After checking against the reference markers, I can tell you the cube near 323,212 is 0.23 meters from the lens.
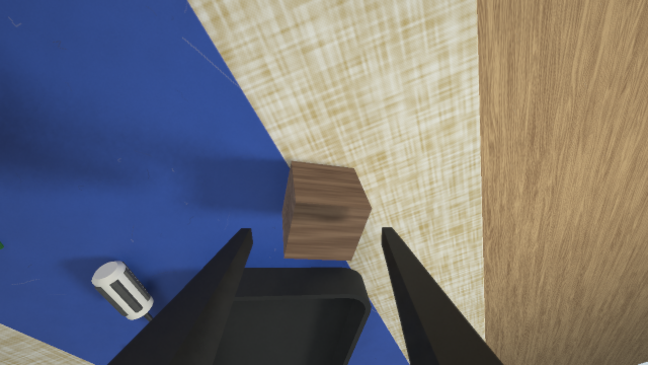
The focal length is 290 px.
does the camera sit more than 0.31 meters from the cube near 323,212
No.

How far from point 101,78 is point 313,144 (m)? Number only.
0.17

